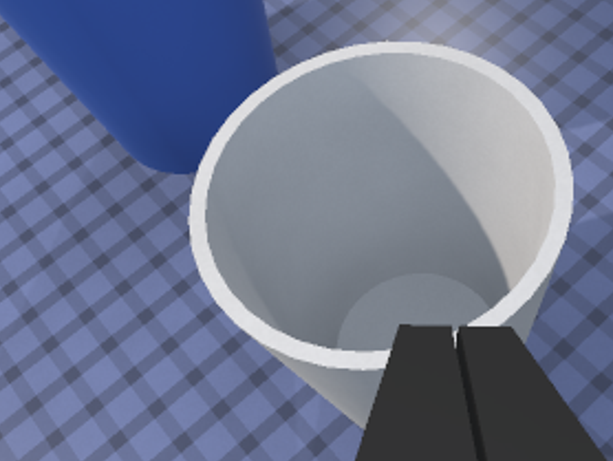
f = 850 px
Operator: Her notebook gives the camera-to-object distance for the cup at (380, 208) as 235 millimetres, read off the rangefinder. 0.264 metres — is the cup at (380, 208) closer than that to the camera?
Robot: Yes
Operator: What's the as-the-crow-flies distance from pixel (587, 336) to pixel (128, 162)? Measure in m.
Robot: 0.171
